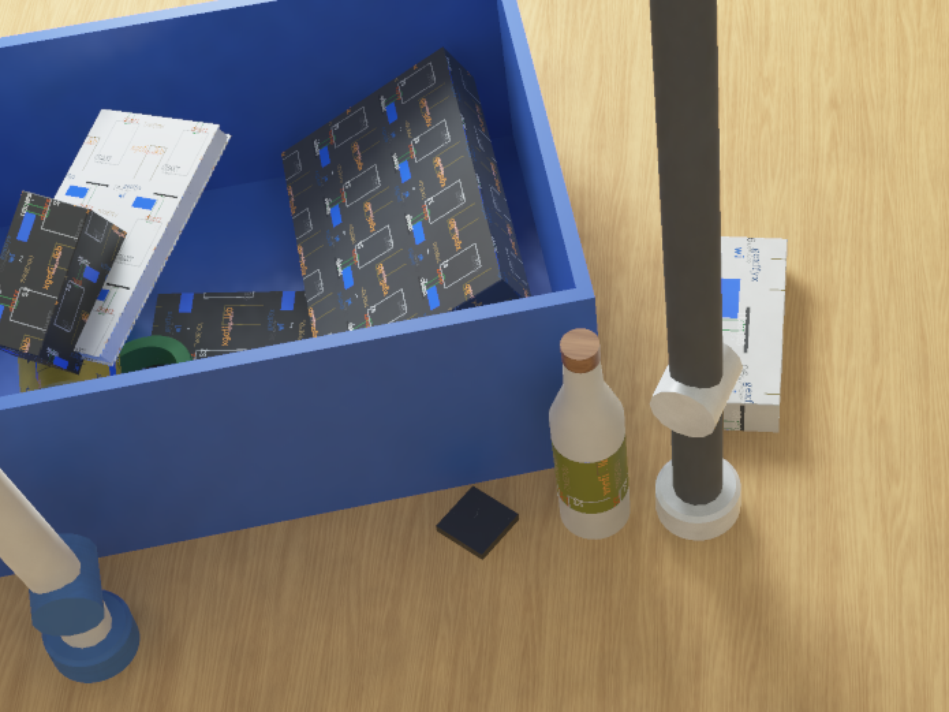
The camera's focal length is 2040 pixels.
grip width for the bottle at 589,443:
0.06 metres
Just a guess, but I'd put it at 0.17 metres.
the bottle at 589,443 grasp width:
0.06 metres
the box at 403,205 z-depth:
1.78 metres
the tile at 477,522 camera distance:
1.72 metres
